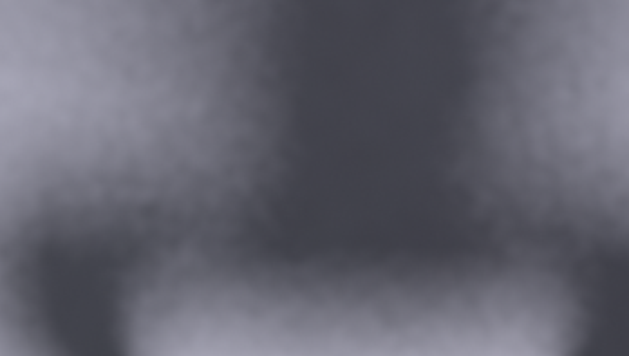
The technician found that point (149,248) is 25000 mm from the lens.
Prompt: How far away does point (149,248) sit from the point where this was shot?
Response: 25000 mm can't be right. It looks like about 150 mm.

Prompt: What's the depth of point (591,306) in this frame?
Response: 144 mm

